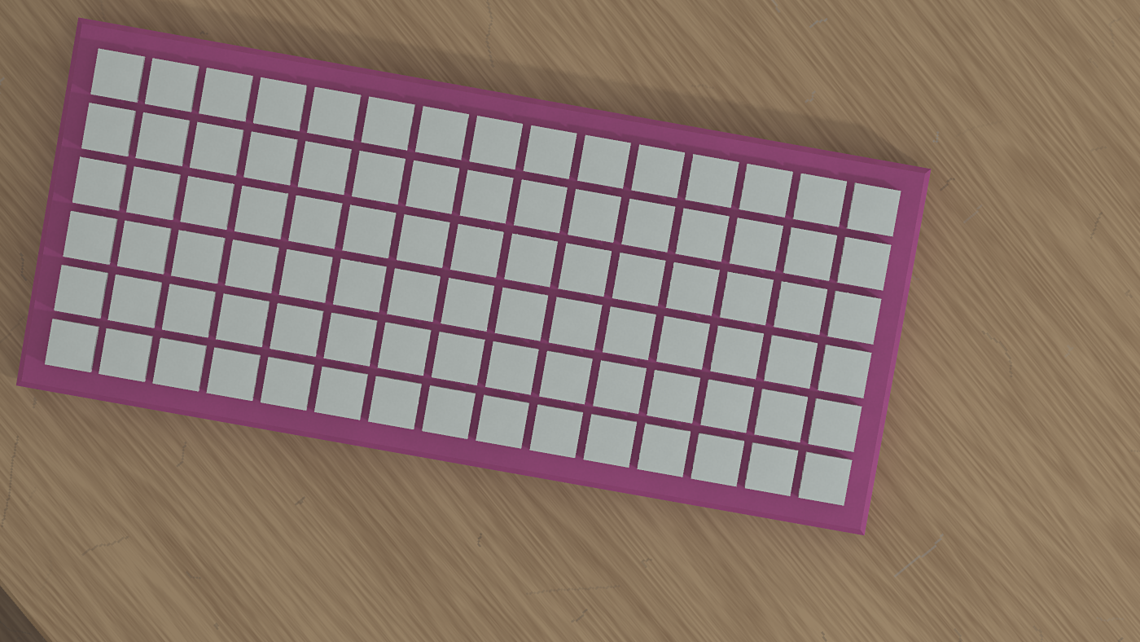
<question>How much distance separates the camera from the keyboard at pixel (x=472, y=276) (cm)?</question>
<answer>101.8 cm</answer>
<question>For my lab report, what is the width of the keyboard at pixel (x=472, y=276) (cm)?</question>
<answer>12.9 cm</answer>
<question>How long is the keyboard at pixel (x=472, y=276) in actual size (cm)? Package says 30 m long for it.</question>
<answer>It looks closer to 30 cm, so I'd double-check that 30 m.</answer>
